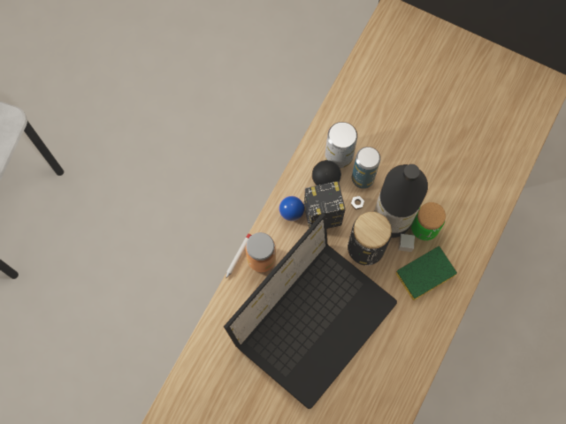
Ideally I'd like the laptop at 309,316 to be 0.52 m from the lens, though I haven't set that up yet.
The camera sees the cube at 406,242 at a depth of 1.83 m.
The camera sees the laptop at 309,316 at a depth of 1.8 m.
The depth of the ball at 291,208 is 1.83 m.
